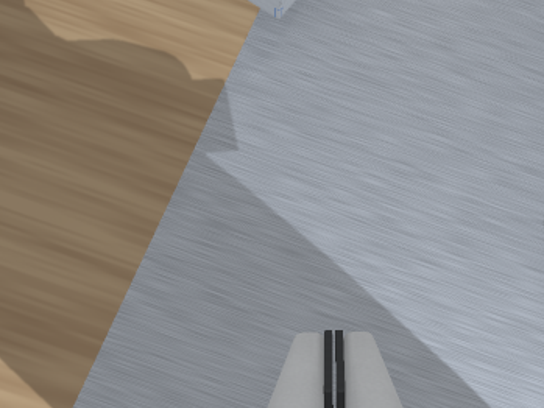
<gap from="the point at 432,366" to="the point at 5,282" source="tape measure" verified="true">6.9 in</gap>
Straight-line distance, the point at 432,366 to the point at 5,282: 6.9 in.
